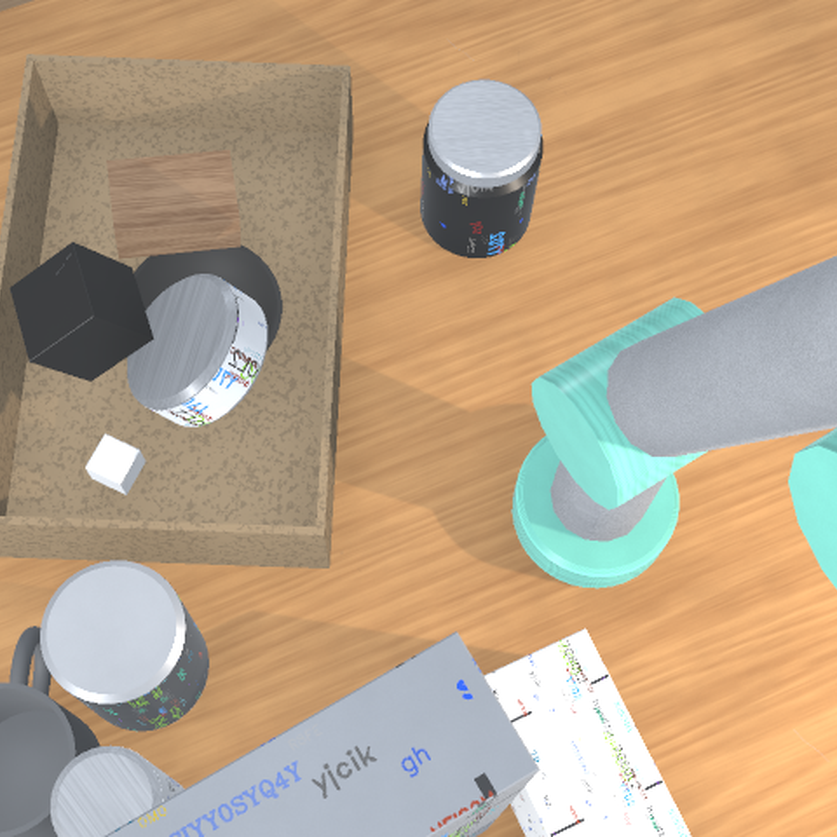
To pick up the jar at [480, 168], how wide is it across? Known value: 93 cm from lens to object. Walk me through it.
Depth ~ 93.0 cm (from the question)
Opposite edges: (422, 166), (538, 171)
Span in the image = sqrt((538 - 422)**2 + (171 - 166)**2) = 116 px
Focal length ~ 1430 px
True span = depth * span in the image / focal length = 93.0 * 116 / 1430 = 7.5 cm
